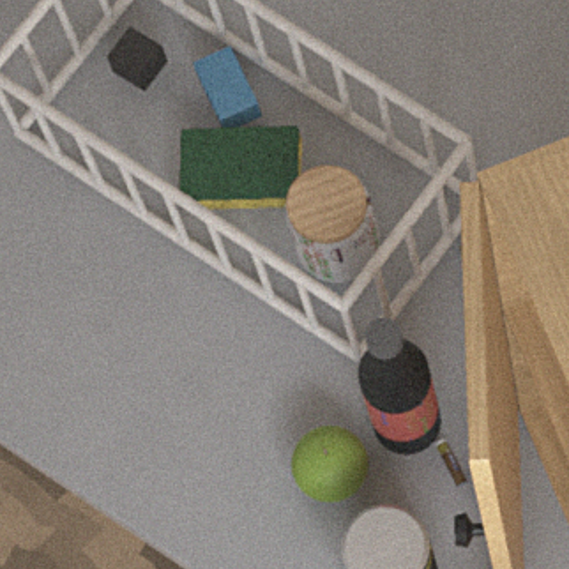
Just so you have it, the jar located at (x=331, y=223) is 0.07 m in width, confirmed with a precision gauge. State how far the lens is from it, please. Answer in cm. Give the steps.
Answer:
True span ≈ 7.0 cm (from the question)
Endpoints: (290, 234), (374, 213)
Apparent span = √((374 - 290)² + (234 - 213)²) = 87 px
Focal length ≈ 3270 px
Depth = focal length · true span / apparent span = 3270 · 7.0 / 87 = 263.1 cm
